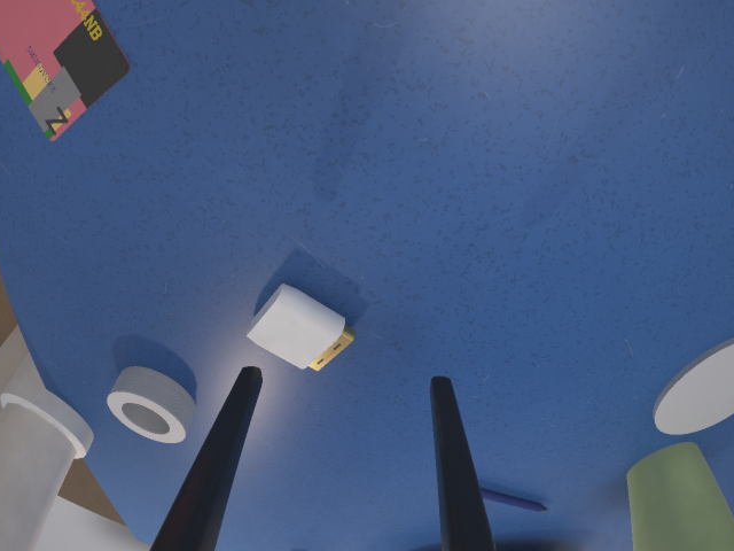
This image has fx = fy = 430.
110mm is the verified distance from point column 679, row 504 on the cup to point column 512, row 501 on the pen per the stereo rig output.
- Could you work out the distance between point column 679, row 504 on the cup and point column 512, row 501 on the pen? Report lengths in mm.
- The answer is 110mm.
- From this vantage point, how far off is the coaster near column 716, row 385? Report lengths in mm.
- The depth is 164mm.
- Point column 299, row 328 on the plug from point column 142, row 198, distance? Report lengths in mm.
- Straight line: 72mm.
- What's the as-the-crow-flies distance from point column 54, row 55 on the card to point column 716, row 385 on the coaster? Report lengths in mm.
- Straight line: 316mm.
